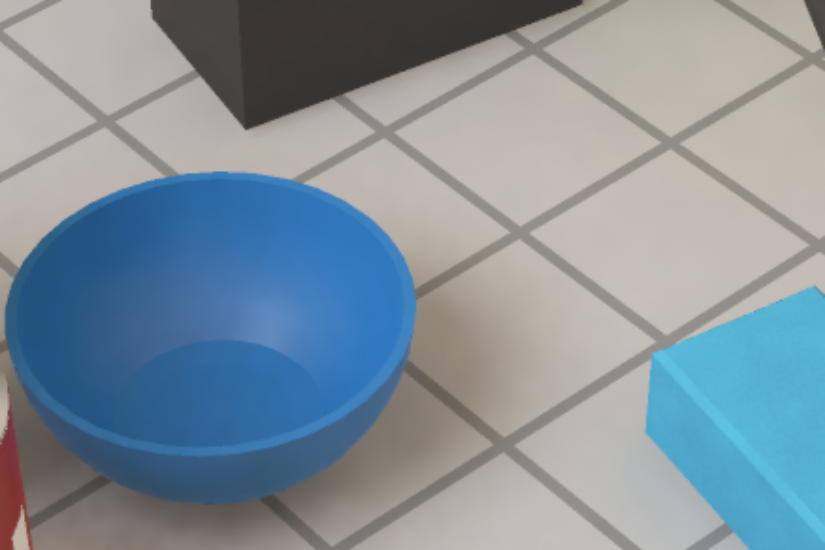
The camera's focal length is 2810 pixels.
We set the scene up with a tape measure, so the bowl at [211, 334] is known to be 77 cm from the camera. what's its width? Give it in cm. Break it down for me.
Distance from the camera = 77.0 cm (given)
Edge pixels: (6, 338), (411, 338)
Apparent size = 411 - 6 = 405 px
Physical size = distance from the camera * apparent size / focal length = 77.0 * 405 / 2810 = 11.1 cm
